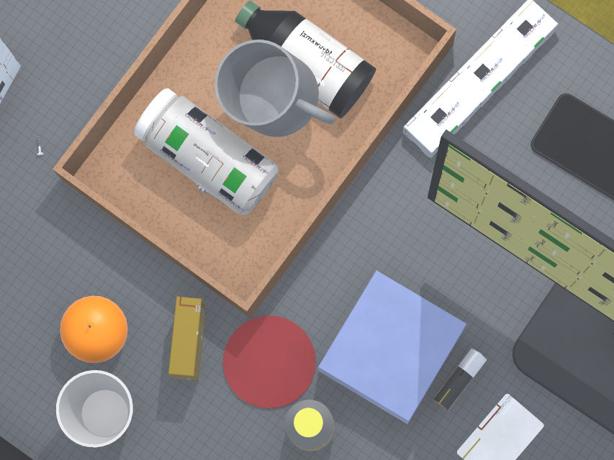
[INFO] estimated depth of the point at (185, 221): 2.2 meters
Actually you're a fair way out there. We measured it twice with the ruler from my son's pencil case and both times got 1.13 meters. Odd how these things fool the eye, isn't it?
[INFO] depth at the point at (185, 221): 1.13 meters
